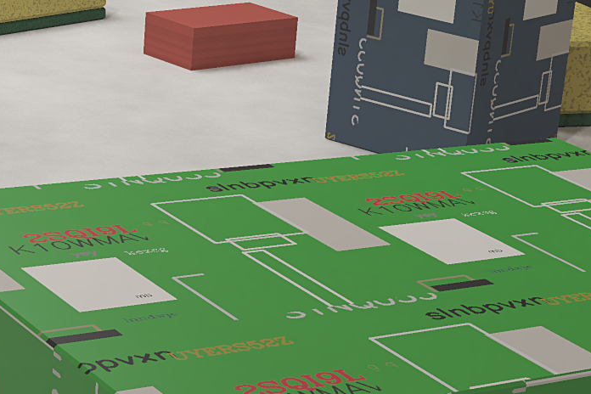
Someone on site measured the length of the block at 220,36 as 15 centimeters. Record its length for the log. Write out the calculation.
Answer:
Actual span = 15.0 cm (your figure)
No estimate is needed, so the answer is 15.0 cm.
